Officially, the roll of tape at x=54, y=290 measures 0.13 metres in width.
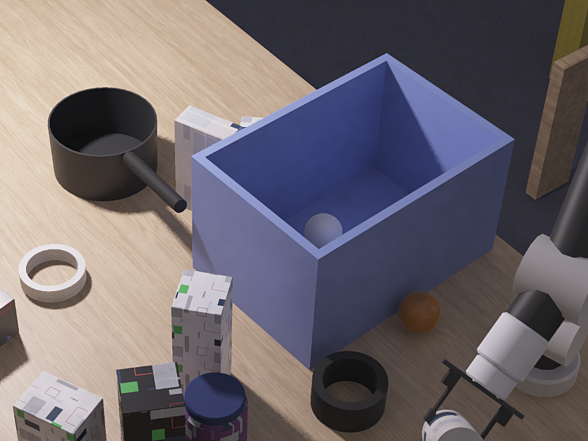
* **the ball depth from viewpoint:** 2.75 metres
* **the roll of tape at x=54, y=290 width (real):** 0.13 metres
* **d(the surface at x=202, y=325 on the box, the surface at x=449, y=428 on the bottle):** 0.5 metres
